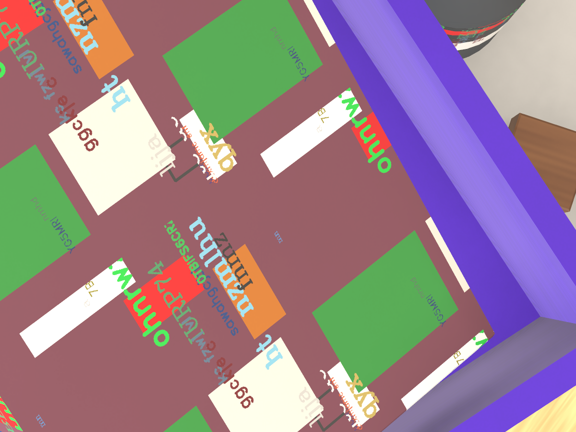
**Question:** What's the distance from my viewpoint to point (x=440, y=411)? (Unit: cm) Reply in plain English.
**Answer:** Its depth is about 70.7 cm.

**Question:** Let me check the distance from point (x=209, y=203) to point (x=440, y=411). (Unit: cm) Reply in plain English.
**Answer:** About 15.3 cm, straight-line.

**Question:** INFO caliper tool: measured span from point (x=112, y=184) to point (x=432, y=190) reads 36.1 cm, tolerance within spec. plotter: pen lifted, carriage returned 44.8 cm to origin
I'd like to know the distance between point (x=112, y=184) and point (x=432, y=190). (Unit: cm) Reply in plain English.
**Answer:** I'll go with the given 36.1 cm.

